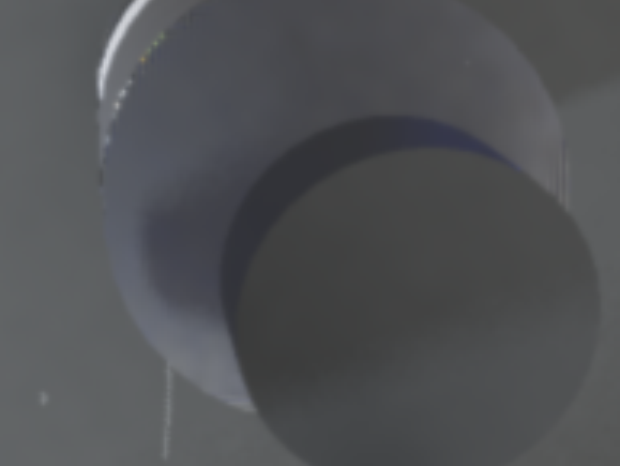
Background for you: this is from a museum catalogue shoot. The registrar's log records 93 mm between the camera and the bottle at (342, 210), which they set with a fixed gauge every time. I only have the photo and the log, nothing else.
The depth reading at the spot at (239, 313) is 94 mm.
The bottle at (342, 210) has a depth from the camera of 93 mm.
